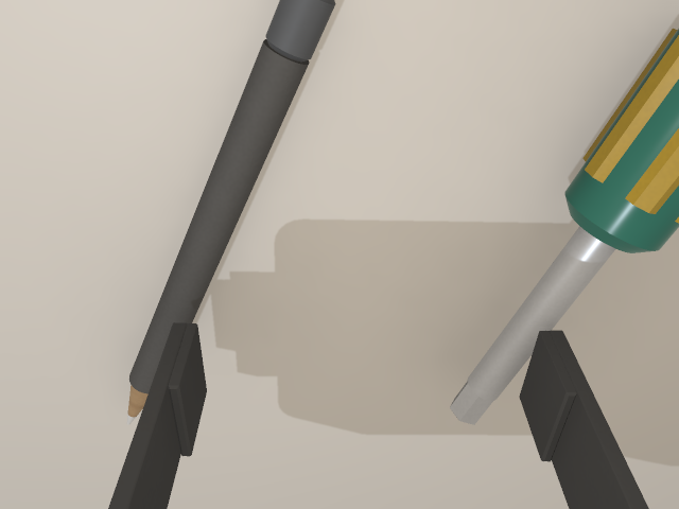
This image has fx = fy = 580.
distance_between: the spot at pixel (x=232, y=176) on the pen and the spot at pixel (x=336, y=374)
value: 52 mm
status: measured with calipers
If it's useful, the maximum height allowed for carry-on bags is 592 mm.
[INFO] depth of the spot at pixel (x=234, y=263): 105 mm
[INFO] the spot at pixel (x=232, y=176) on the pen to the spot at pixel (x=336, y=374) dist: 52 mm
